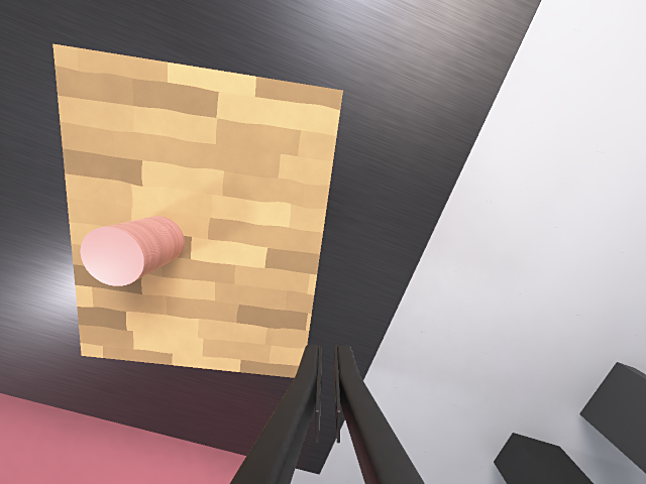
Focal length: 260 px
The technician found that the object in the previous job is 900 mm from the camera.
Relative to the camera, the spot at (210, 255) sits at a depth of 272 mm.
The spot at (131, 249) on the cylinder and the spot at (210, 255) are 76 mm apart.
